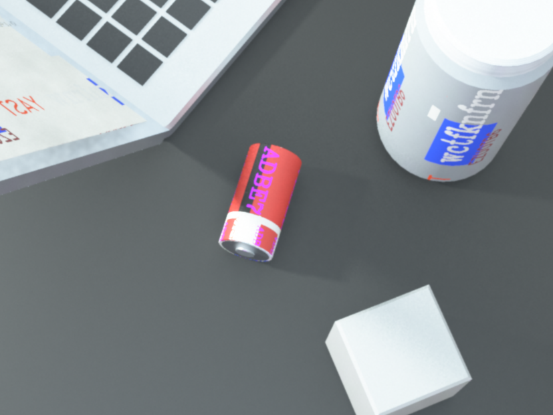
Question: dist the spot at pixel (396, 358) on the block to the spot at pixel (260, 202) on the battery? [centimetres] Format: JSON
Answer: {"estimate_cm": 9.8}

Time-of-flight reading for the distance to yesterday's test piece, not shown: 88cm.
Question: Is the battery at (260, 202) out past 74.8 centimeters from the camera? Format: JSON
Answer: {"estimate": false}

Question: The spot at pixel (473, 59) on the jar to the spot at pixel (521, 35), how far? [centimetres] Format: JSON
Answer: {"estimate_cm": 2.2}

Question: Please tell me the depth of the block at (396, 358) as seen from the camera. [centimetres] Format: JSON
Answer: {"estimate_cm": 57.2}

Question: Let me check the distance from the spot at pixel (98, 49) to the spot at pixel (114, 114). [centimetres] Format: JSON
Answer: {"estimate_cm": 5.3}

